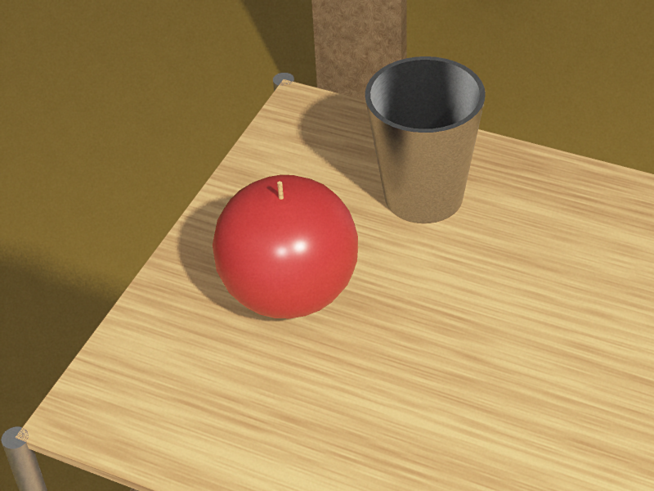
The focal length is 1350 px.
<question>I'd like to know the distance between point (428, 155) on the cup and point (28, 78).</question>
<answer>Approx. 223.2 cm.</answer>
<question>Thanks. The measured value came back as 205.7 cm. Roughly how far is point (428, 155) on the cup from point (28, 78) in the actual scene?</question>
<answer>205.7 cm.</answer>
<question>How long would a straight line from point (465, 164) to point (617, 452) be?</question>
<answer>Approx. 16.9 cm.</answer>
